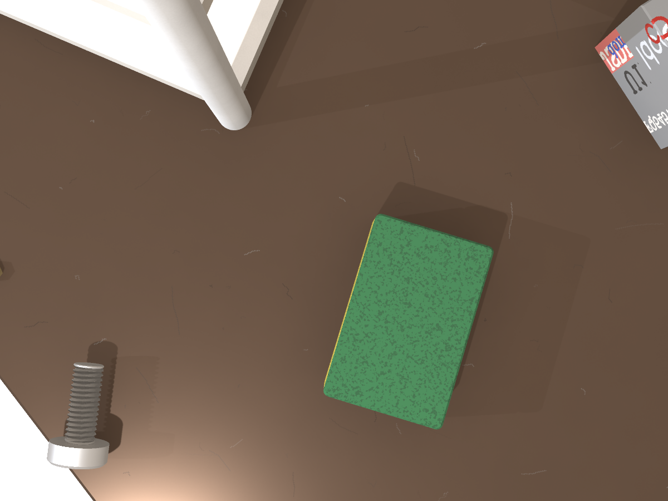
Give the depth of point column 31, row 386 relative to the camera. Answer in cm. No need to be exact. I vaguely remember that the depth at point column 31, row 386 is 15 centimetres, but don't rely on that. 47 centimetres
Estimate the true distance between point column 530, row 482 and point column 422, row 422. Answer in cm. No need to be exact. 8 centimetres
